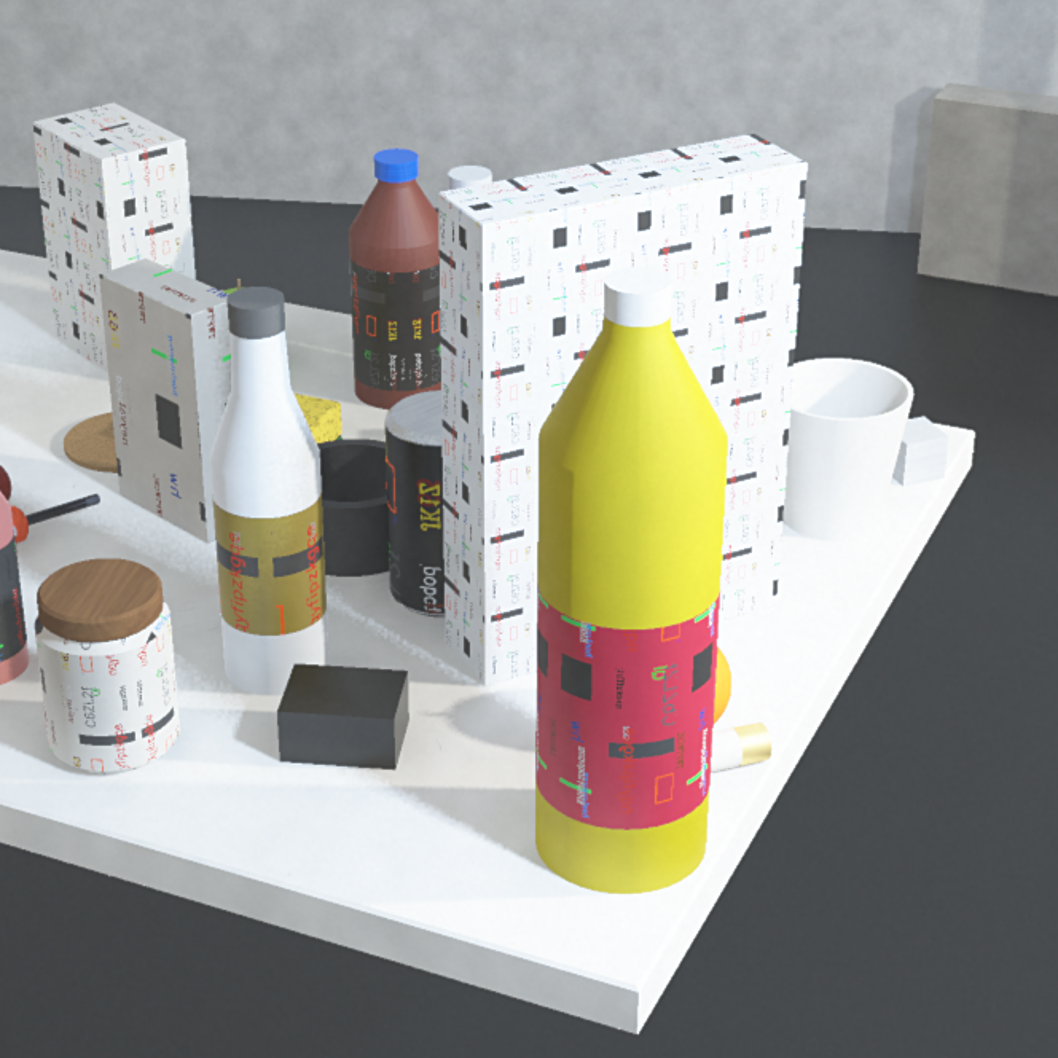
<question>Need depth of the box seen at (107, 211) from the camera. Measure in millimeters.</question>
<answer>About 1592 mm</answer>
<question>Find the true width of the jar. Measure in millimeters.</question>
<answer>About 70 mm</answer>
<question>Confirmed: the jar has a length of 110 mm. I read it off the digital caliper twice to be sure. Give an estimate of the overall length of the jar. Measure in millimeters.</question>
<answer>110 mm</answer>
